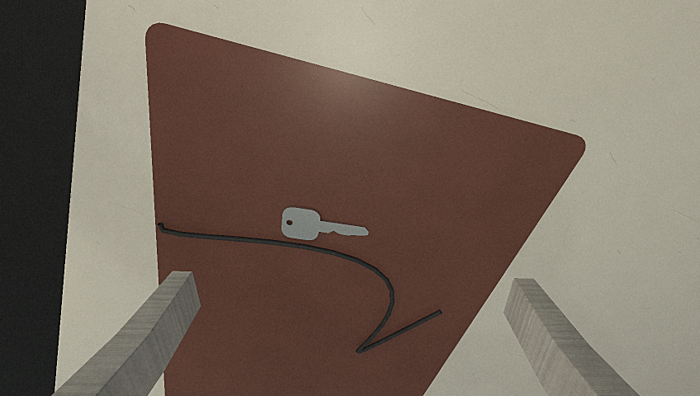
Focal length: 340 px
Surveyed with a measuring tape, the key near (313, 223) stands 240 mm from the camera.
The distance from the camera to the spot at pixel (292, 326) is 303 mm.
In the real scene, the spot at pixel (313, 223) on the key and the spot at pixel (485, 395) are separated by 278 mm, point to point.
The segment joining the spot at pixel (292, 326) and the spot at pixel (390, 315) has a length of 89 mm.
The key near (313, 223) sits 240 mm from the camera.
